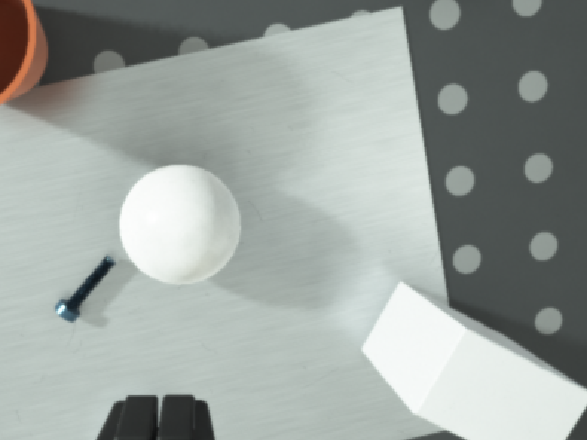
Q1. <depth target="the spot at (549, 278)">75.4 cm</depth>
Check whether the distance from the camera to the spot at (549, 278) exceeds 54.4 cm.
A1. yep

